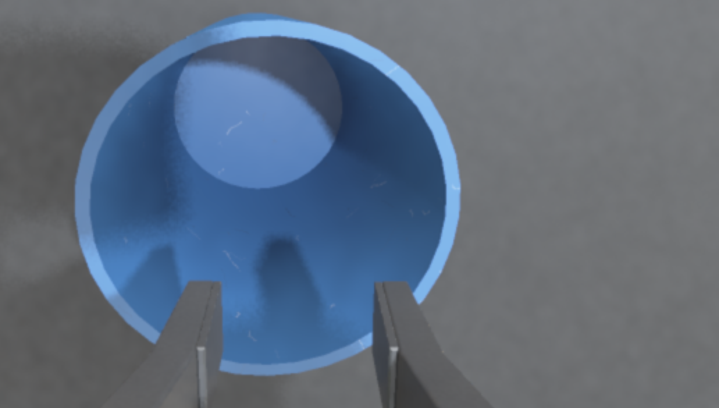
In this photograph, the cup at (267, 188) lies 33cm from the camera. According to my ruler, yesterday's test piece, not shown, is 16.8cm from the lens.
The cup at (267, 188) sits 33cm from the camera.
